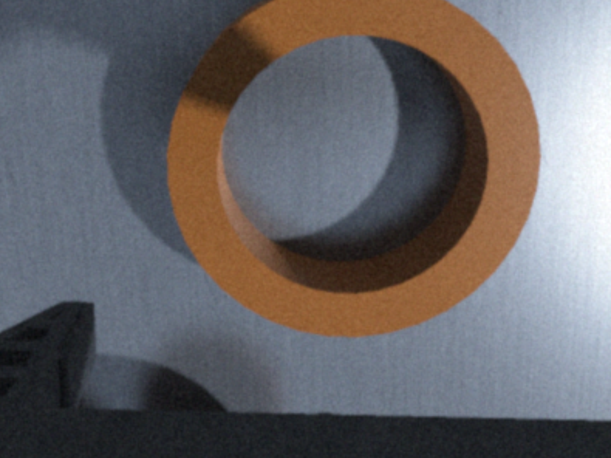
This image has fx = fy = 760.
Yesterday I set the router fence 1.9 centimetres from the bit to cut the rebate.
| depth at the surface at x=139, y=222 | 24 centimetres |
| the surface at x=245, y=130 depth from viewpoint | 24 centimetres |
